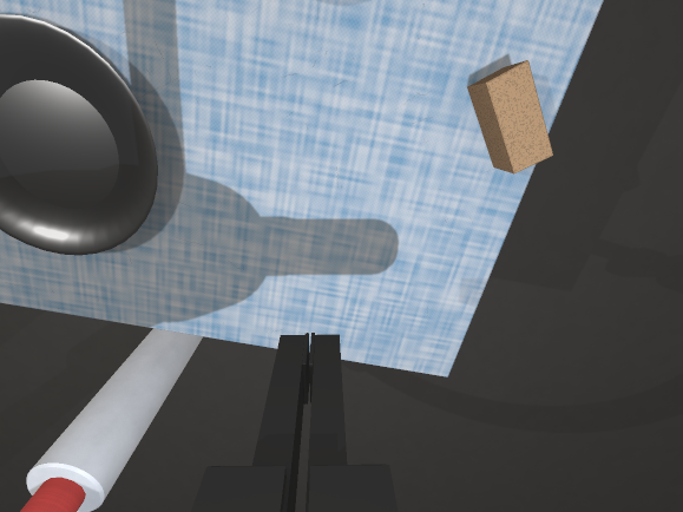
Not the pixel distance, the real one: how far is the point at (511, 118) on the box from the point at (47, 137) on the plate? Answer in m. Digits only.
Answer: 0.339
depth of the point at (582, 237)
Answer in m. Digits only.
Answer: 1.045
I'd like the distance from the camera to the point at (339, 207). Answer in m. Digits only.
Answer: 0.289
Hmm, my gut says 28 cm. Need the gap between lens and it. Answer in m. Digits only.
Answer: 0.289
